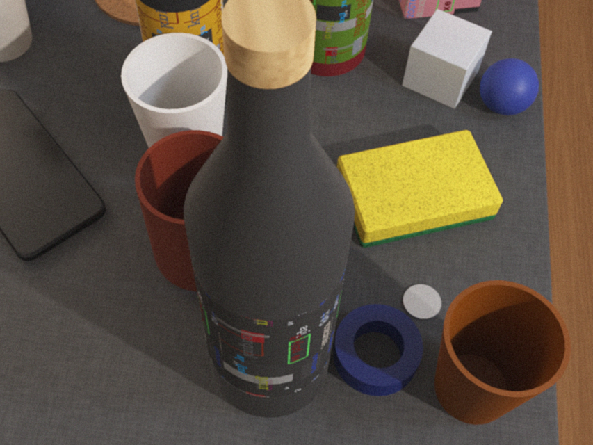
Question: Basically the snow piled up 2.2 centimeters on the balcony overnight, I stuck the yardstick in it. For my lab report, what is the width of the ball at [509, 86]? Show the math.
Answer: Depth ≈ 58.1 cm
Edges: (488, 107), (529, 66)
Size in the image = √((529 - 488)² + (107 - 66)²) = 58 px
Focal length ≈ 770 px
Real size = depth · size in the image / focal length = 58.1 · 58 / 770 = 4.4 cm
